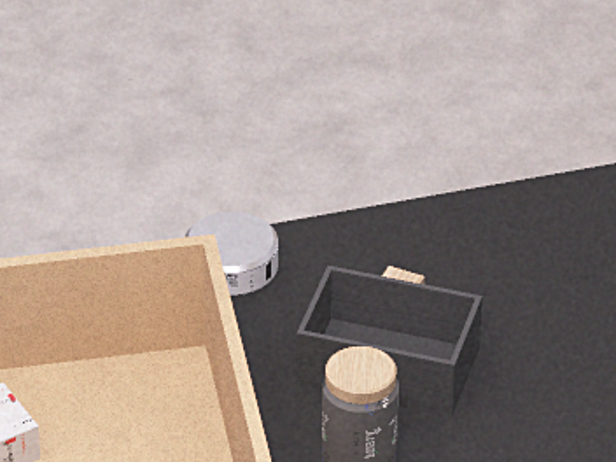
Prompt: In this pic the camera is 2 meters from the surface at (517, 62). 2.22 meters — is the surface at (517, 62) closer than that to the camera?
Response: yes

